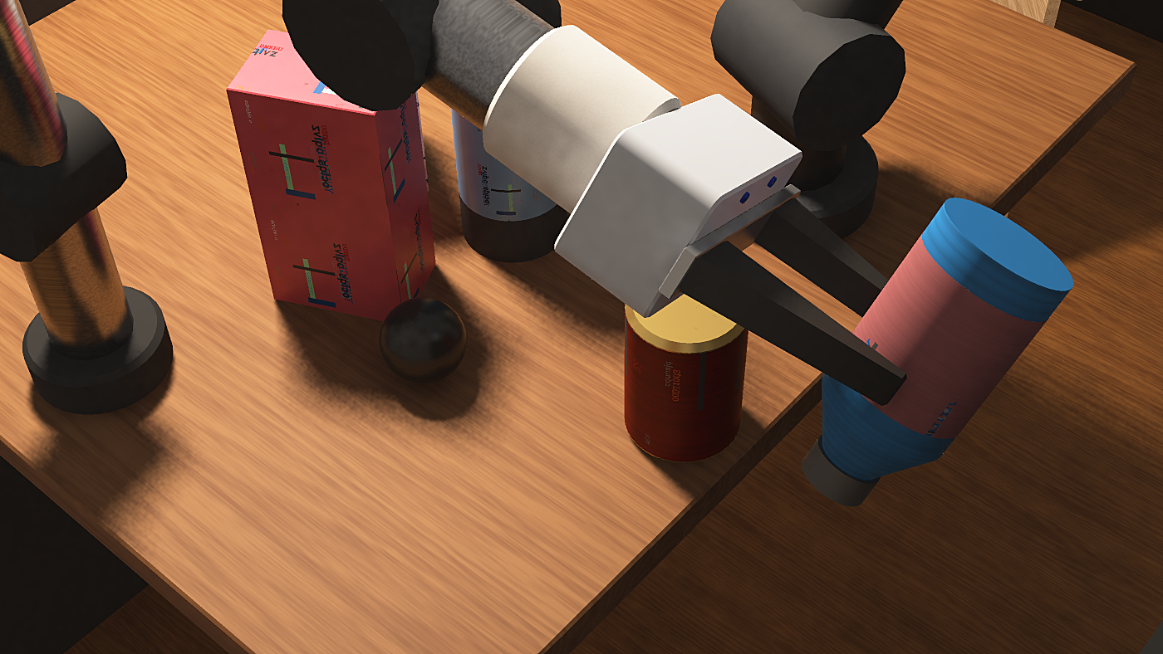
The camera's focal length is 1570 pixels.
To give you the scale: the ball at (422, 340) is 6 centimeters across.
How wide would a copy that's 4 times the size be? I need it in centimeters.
24 centimeters.

